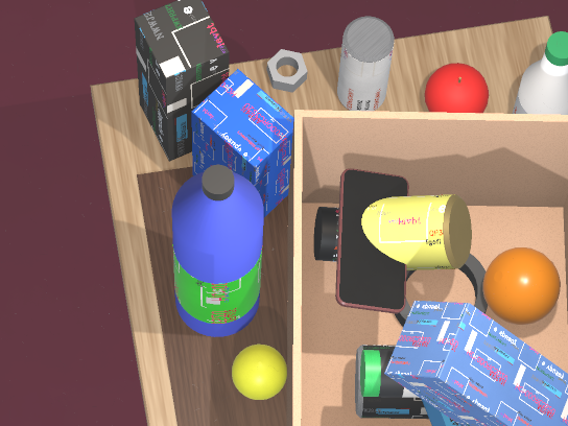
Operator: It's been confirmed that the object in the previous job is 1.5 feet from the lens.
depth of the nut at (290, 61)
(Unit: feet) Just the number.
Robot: 8.7
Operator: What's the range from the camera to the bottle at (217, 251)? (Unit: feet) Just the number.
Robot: 7.6
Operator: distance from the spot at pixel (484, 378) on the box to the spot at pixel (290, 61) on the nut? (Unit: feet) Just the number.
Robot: 1.7
